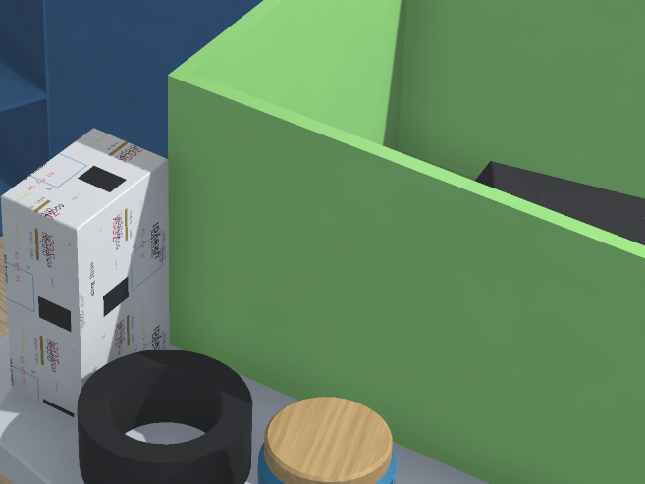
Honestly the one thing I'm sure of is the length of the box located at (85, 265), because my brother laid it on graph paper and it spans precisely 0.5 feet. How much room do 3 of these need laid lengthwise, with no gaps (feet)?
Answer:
1.5 feet
